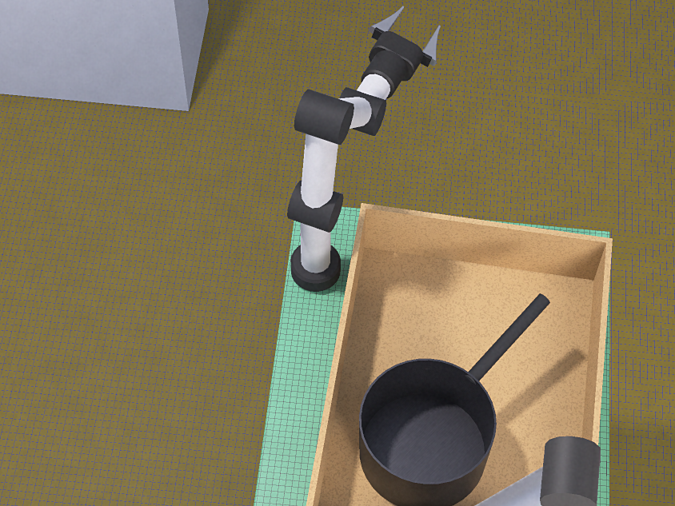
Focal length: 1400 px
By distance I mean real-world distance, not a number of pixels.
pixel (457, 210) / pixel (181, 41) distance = 0.75 m
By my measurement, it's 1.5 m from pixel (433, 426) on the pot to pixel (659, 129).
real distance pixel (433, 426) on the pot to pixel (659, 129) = 1.5 m
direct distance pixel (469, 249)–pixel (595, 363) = 0.29 m
